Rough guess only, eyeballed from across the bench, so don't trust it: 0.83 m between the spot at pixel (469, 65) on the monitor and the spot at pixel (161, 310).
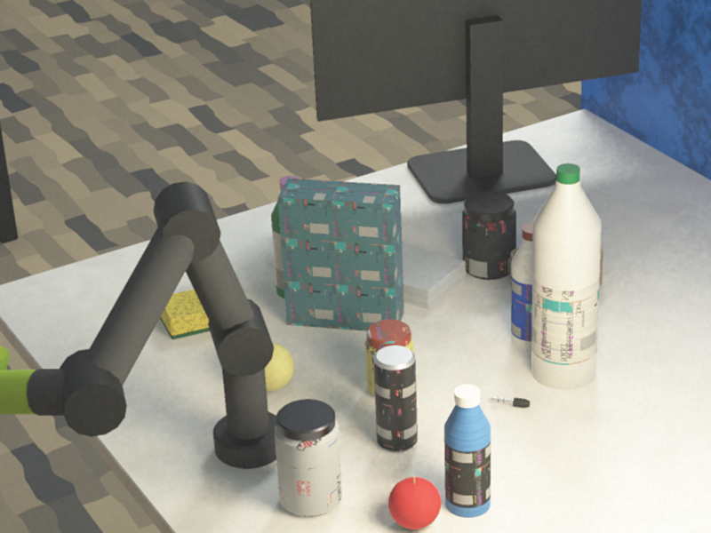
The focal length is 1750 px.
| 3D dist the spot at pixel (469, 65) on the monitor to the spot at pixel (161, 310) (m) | 0.94 |
